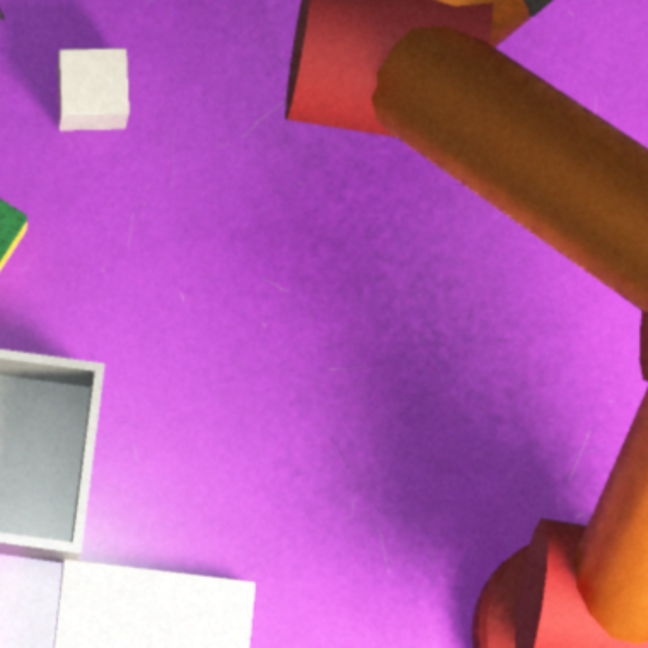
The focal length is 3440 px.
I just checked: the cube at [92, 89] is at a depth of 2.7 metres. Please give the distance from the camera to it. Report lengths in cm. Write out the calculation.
Distance ≈ 270.0 cm (given)
Answer: 270.0 cm
